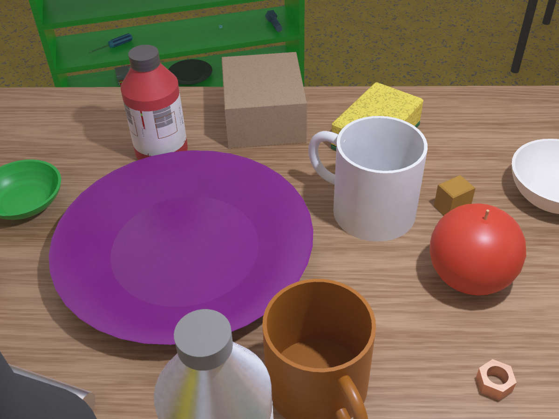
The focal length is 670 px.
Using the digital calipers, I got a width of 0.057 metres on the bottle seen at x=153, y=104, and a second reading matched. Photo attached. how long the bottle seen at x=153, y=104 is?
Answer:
0.115 metres
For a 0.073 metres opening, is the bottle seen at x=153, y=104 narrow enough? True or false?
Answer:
true
